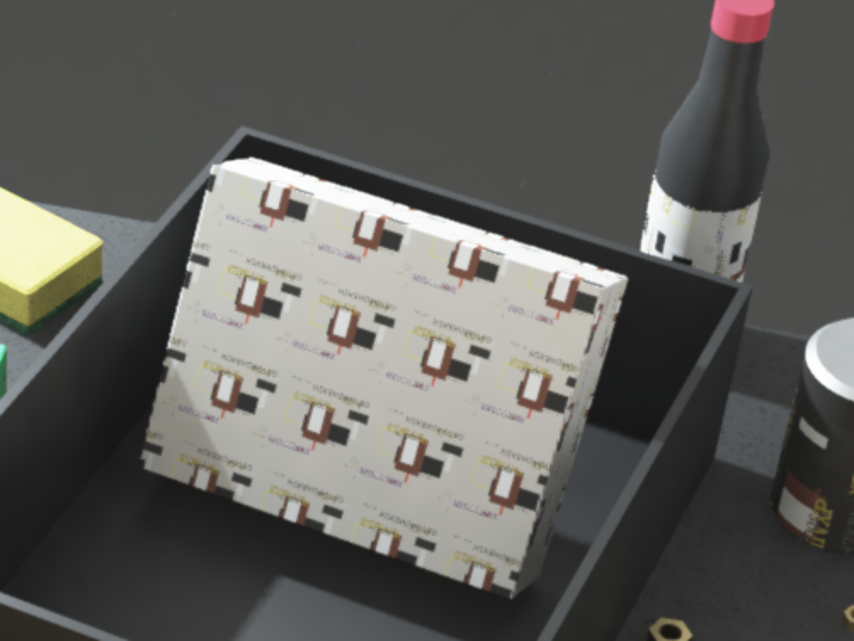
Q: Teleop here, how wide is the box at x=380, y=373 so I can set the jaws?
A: 0.22 m.
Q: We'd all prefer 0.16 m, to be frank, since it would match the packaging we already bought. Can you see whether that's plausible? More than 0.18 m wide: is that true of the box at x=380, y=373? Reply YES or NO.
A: YES.
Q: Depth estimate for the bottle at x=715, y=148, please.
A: 1.47 m.
